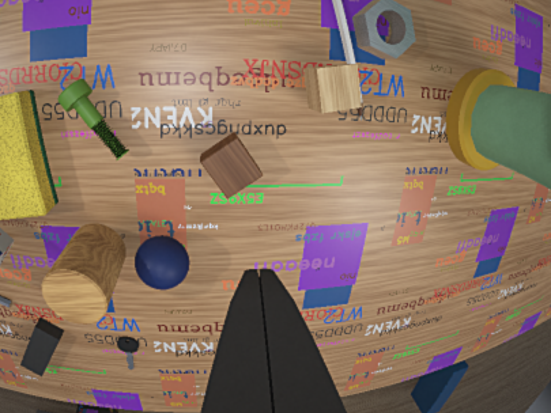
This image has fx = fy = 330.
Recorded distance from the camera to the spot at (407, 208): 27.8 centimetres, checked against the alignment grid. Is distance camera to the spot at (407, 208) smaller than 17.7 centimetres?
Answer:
no
